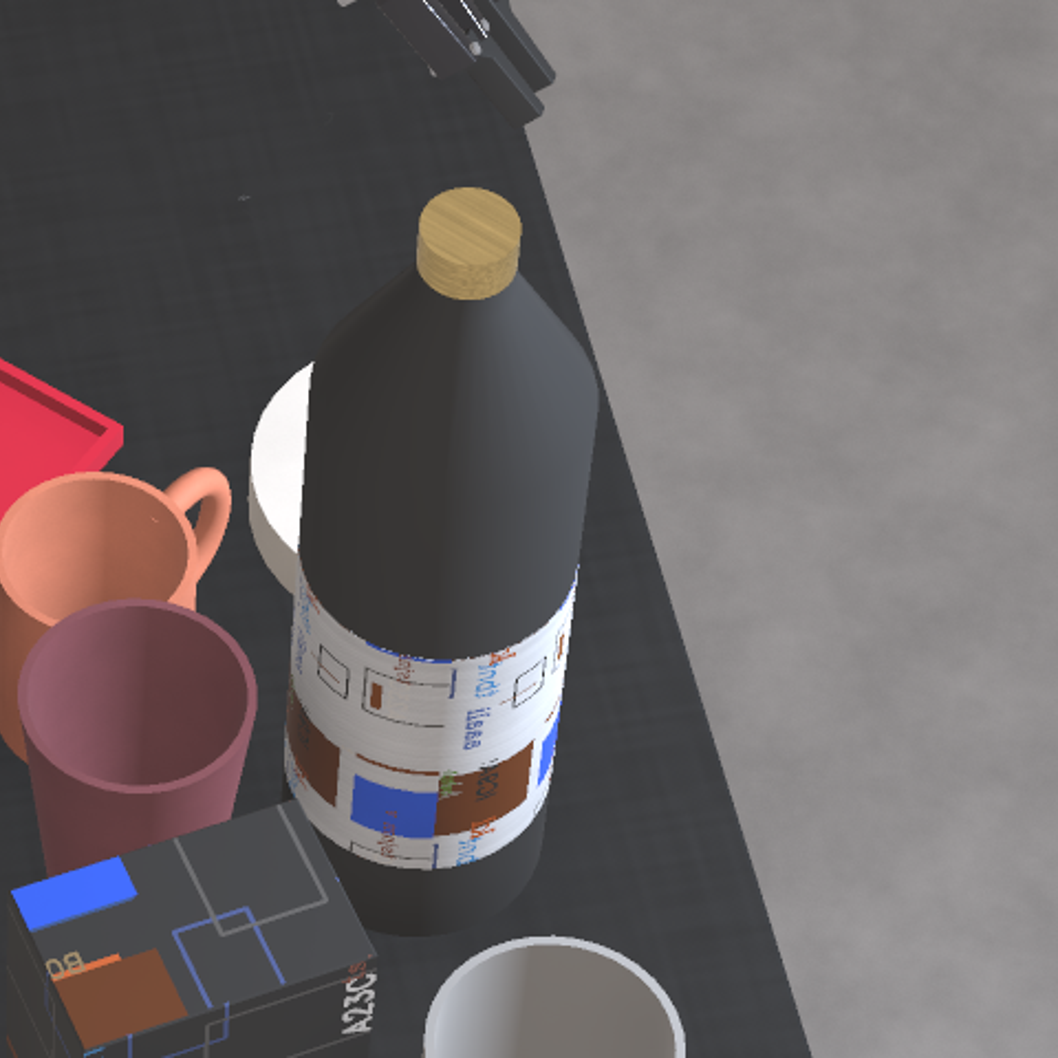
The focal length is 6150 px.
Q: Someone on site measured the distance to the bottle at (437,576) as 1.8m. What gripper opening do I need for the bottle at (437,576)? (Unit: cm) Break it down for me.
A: Distance from the camera = 180.0 cm (given)
Endpoints: (297, 552), (576, 571)
Size in the image = √((576 - 297)² + (571 - 552)²) = 280 px
True size = distance from the camera · size in the image / focal length = 180.0 · 280 / 6150 = 8.2 cm
